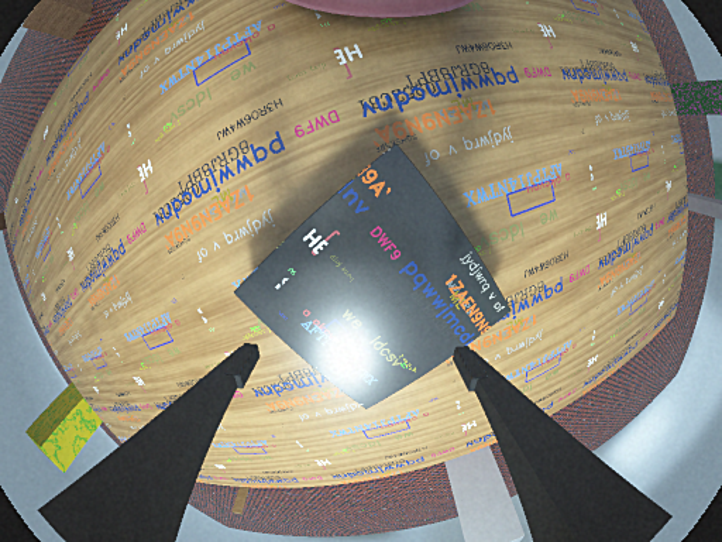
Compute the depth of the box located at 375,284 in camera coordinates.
15.2 cm
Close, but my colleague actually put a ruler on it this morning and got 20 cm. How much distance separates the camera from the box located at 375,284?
20 cm
